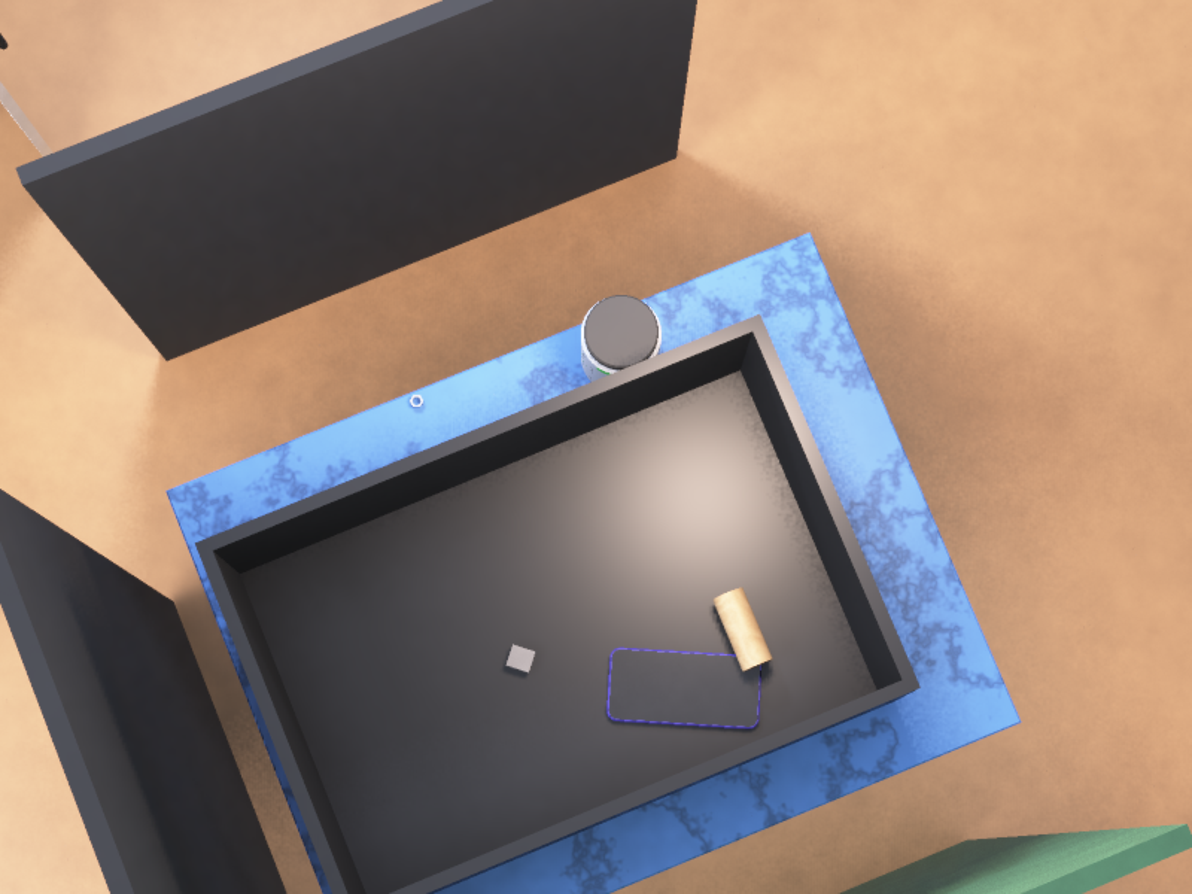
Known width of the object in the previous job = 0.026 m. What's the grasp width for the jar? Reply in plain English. The width across the jar works out to 0.08 m.
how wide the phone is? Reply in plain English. The physical width of the phone comes out to 0.08 m.
